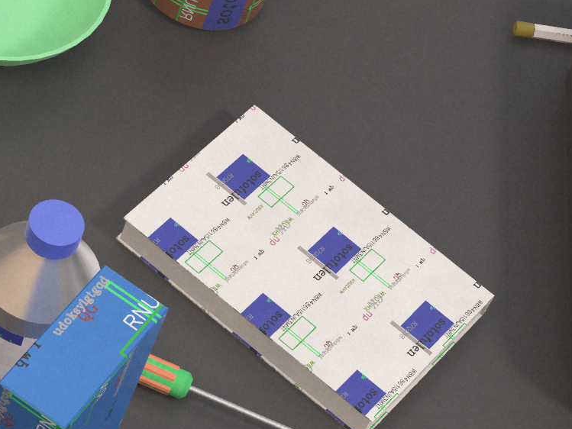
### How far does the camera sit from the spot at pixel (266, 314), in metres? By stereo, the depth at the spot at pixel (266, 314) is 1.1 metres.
1.1

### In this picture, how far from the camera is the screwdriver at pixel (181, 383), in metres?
1.07

